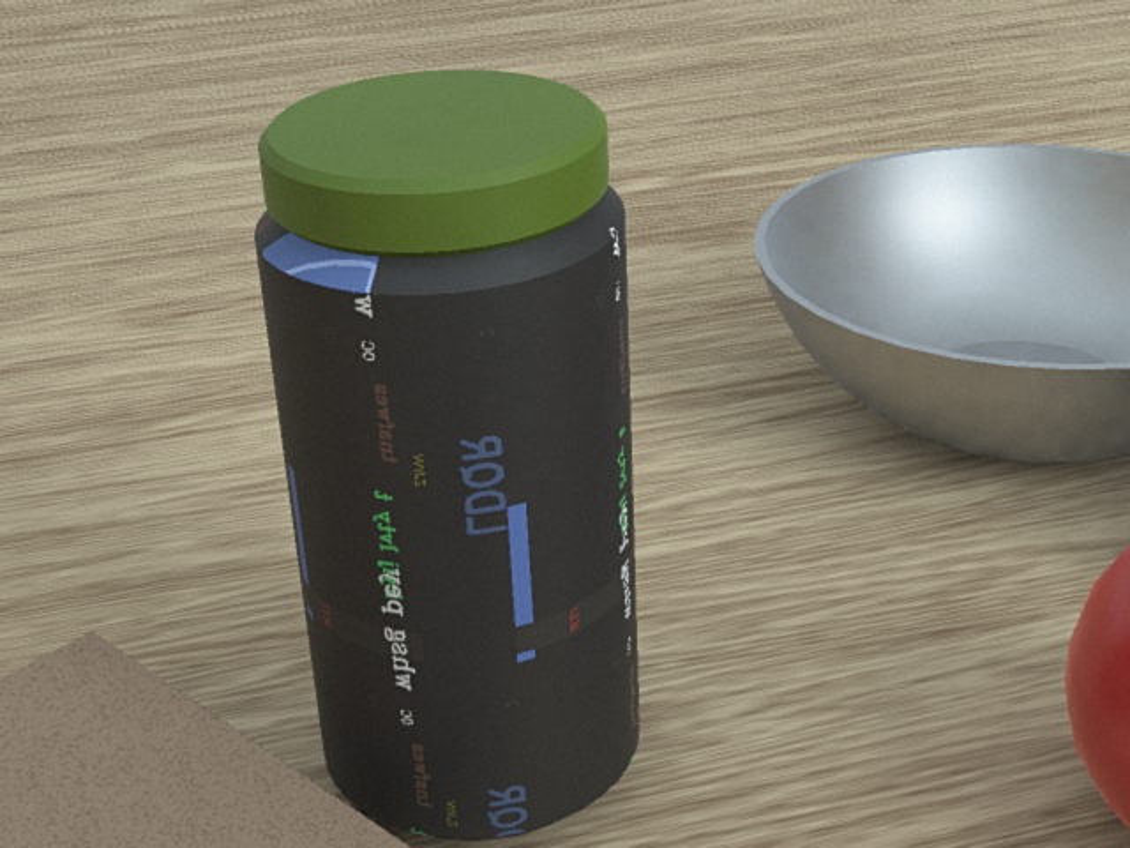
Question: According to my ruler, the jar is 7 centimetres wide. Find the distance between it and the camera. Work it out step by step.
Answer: Actual size = 7.0 cm (as stated)
Edges: (286, 478), (631, 431)
Size in the image = sqrt((631 - 286)^2 + (478 - 431)^2) = 348 px
Focal length ≈ 1800 px
Distance from the camera = focal length * actual size / size in the image = 1800 * 7.0 / 348 = 36.2 cm
